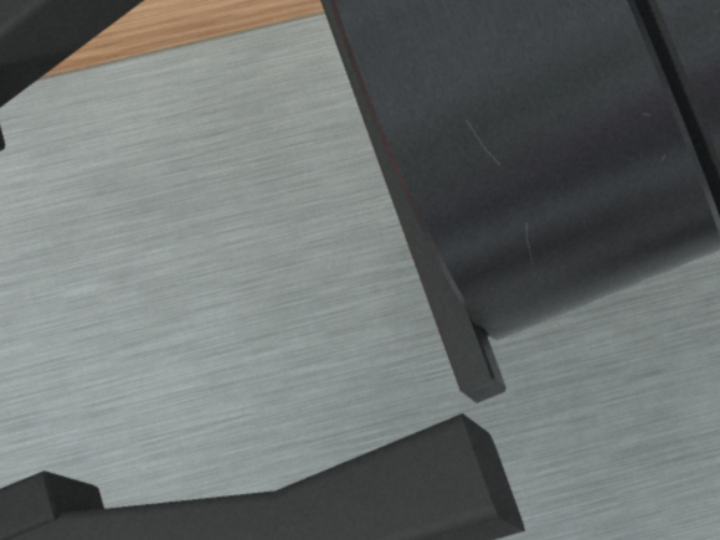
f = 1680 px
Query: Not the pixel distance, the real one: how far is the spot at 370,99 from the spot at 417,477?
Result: 5.8 centimeters
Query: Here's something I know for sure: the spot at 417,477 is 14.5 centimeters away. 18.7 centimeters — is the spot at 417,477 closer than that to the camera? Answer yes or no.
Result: yes
